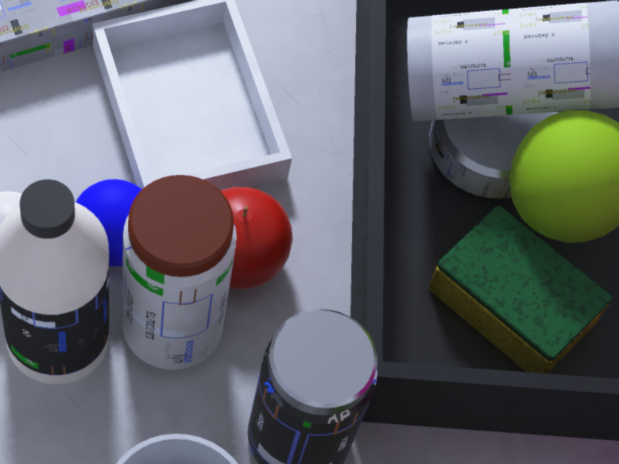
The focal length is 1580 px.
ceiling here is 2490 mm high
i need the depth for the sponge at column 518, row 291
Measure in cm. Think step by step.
Actual span: about 9.5 cm
Edge pixels: (460, 241), (577, 341)
Span in the image = sqrt((577 - 460)^2 + (341 - 241)^2) = 154 px
Distance from the camera = focal length * actual span / span in the image = 1580 * 9.5 / 154 = 97.5 cm
